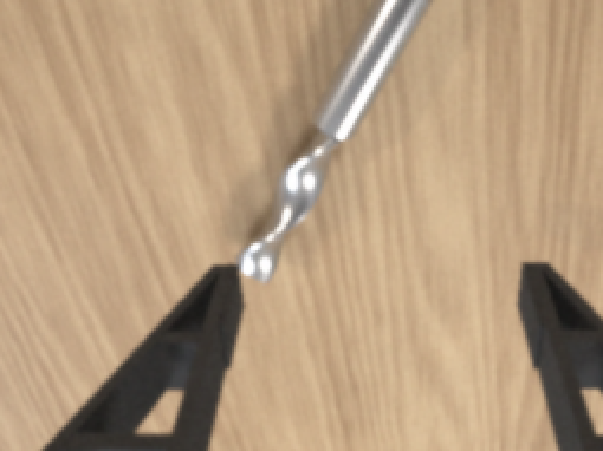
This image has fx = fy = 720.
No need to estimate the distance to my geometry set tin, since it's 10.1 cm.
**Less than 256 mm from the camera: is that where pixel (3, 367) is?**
Yes

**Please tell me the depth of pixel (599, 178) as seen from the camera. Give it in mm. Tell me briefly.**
It's about 159 mm away.

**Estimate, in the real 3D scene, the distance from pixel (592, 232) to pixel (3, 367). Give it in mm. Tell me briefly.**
Approximately 154 mm.

